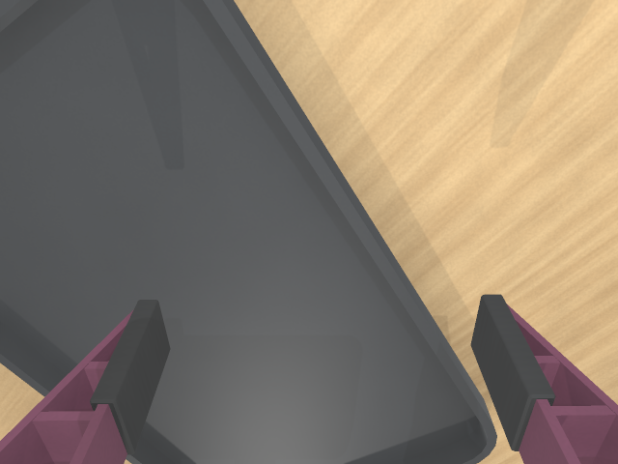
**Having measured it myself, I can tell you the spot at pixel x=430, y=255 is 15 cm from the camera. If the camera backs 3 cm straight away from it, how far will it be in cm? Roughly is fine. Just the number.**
18

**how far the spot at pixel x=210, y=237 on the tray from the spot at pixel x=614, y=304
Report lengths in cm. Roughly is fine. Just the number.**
14

